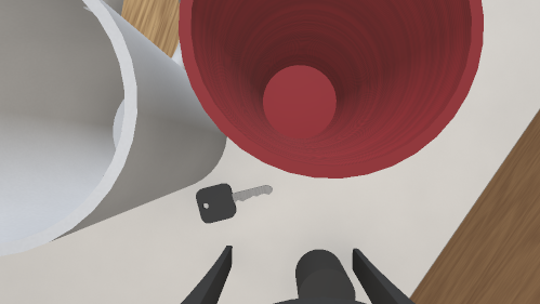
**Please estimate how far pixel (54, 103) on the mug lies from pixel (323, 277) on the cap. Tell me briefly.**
Roughly 15.6 cm.

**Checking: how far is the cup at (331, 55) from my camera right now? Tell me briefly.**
That's 13.9 cm.

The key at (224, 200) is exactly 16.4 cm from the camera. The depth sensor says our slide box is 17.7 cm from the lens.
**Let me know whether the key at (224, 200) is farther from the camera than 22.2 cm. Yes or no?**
no

